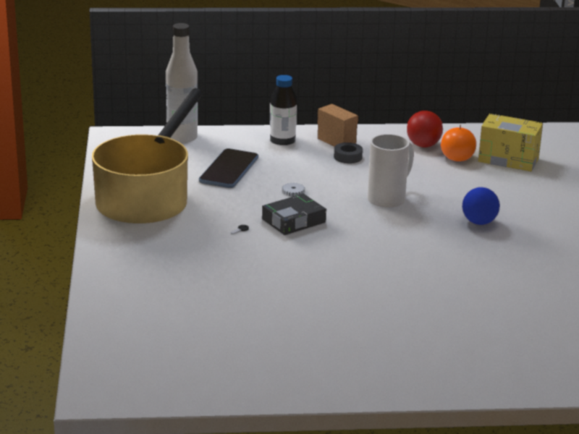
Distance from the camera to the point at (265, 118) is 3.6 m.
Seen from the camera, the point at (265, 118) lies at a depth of 3.6 m.
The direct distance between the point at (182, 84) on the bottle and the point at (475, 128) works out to 0.69 m.
